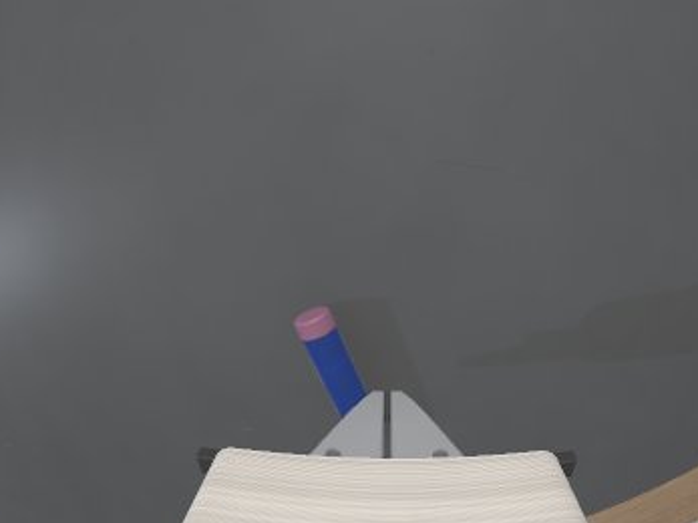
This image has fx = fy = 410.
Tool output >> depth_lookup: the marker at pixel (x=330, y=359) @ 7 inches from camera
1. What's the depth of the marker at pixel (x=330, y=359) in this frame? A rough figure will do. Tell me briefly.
Depth: 7 inches.
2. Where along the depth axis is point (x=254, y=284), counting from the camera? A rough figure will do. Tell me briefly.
7 inches.
